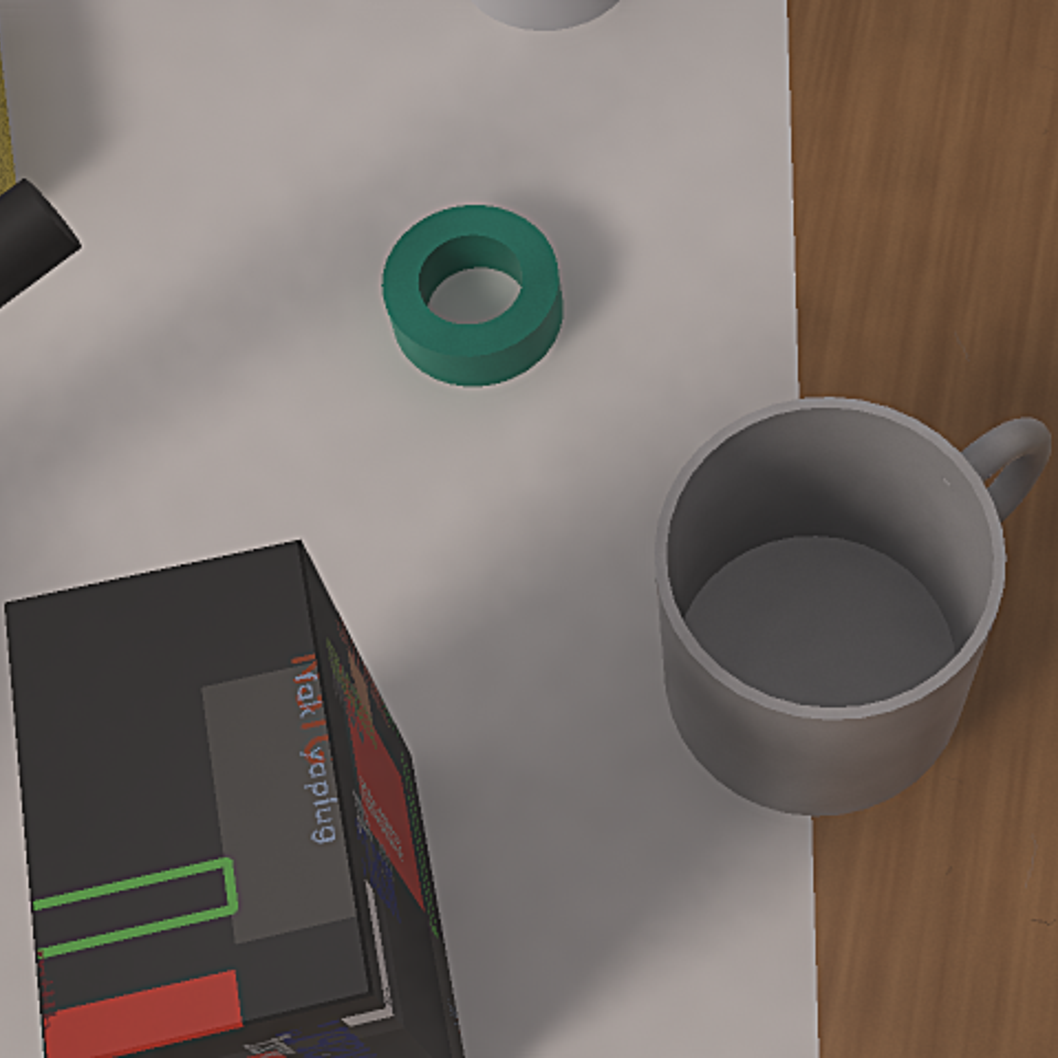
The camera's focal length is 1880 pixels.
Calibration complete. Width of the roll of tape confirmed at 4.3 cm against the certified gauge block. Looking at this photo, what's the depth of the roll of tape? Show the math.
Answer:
Actual size ≈ 4.3 cm (from the question)
Opposite edges: (389, 312), (557, 279)
Size in the image = √((557 − 389)² + (312 − 279)²) = 171 px
Depth = focal length × actual size ÷ size in the image = 1880 × 4.3 ÷ 171 = 47.3 cm
